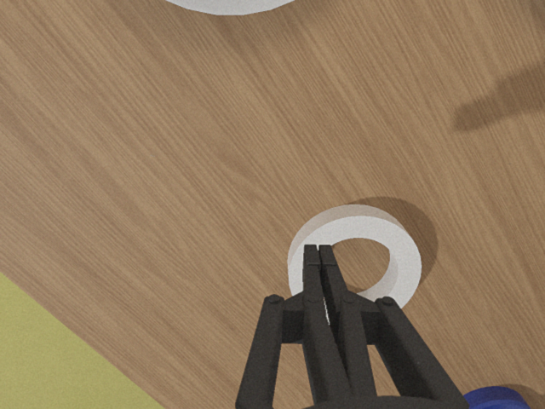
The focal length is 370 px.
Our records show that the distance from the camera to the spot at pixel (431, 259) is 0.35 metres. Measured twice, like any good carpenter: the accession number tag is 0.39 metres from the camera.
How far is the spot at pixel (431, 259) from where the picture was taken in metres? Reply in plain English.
The depth is 0.35 metres.
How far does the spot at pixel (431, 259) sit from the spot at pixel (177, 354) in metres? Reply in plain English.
It comes to 0.28 metres.
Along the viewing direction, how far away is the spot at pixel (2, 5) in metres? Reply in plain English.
Depth: 0.27 metres.
